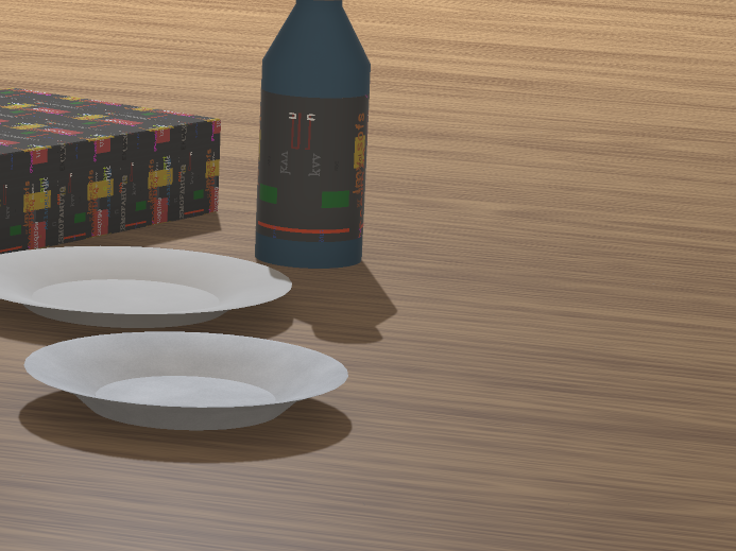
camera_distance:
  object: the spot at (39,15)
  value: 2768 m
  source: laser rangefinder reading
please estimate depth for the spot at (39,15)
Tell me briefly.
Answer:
That 2768 m doesn't fit this picture. I'd estimate 2768 millimeters.
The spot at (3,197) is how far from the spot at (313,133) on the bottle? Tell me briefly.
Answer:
Around 175 millimeters, point to point.
